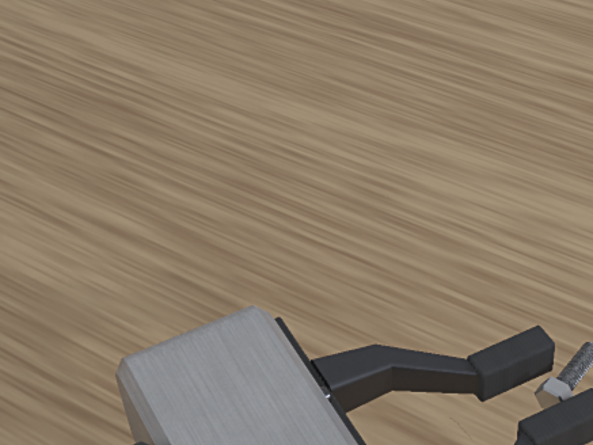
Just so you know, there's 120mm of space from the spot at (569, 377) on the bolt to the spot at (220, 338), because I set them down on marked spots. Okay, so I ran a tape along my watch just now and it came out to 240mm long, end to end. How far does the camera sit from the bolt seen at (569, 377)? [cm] 44.2 cm
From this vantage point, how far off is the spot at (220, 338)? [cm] 43.6 cm
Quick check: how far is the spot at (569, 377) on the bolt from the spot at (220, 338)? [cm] 12 cm
